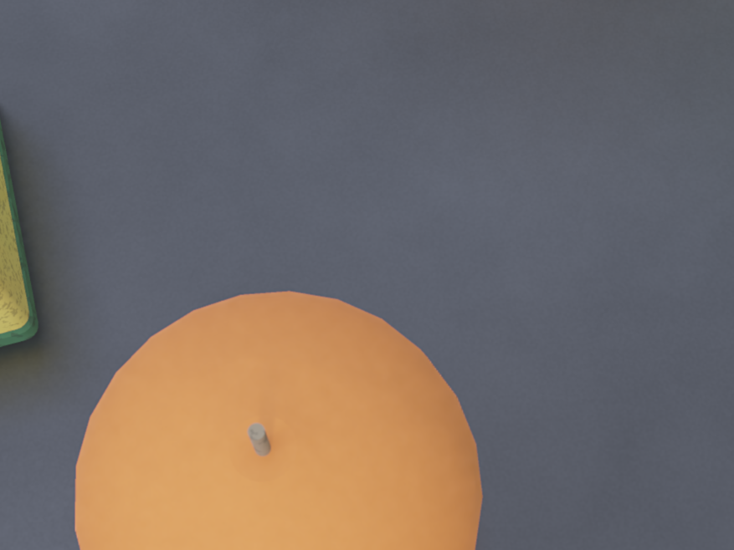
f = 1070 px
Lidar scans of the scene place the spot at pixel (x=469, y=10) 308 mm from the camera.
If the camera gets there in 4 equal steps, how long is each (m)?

0.077 m.

